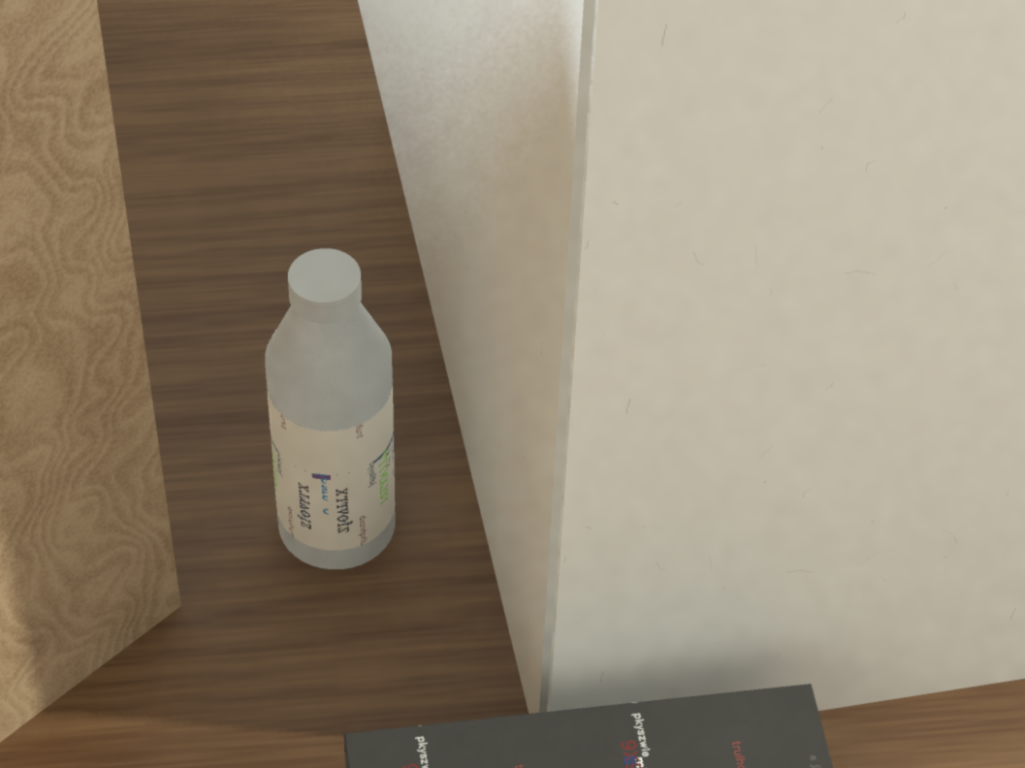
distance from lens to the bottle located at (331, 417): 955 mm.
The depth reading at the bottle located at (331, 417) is 955 mm.
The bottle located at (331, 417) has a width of 48 mm.
